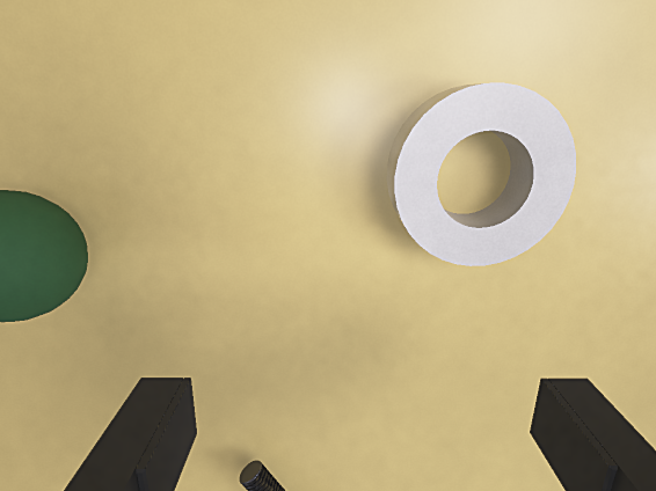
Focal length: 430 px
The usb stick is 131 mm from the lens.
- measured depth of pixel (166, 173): 159 mm
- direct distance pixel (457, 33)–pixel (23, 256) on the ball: 151 mm
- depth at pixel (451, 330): 180 mm
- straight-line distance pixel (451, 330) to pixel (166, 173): 128 mm
